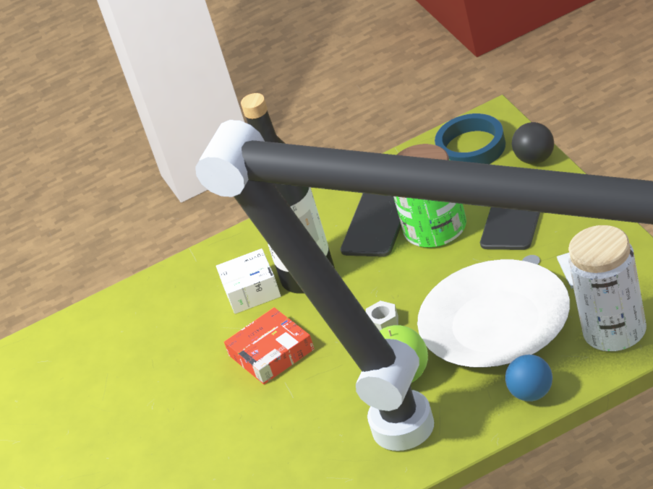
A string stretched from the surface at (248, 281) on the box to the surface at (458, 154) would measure 0.36 m.
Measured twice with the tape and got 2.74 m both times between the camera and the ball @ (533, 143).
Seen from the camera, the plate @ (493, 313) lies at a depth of 2.57 m.
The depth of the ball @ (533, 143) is 2.74 m.
